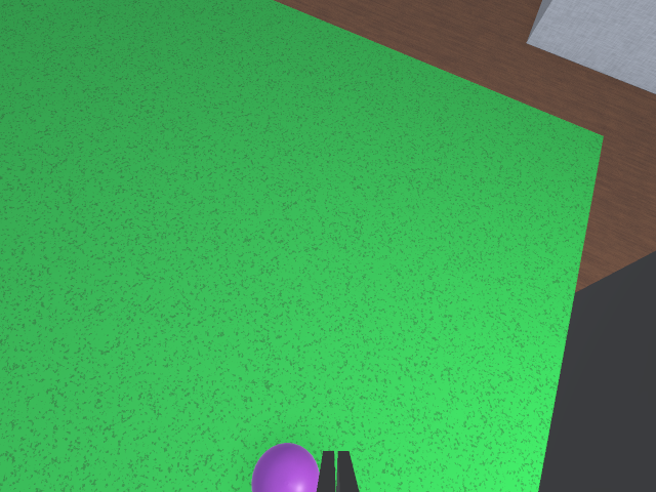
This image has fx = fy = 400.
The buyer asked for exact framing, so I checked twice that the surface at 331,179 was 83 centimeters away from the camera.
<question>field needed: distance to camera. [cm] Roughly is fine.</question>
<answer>83</answer>
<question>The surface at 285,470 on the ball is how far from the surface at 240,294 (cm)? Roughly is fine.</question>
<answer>30</answer>
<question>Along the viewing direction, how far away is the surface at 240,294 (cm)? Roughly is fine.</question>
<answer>70</answer>
